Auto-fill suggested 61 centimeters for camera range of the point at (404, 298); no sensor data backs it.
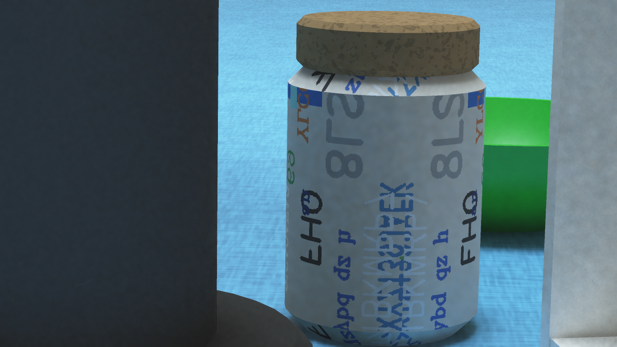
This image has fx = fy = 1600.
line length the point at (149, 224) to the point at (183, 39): 3.9 centimeters
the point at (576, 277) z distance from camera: 46 centimeters
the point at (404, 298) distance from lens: 47.1 centimeters
